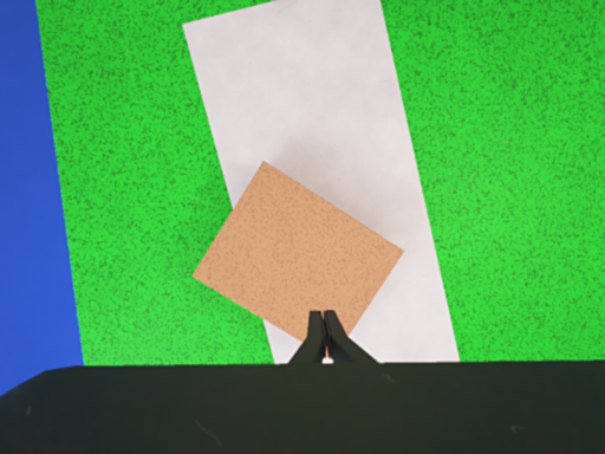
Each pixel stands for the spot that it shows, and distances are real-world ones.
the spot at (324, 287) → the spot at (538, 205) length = 30.8cm
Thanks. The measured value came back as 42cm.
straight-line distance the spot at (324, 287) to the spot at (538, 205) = 42cm
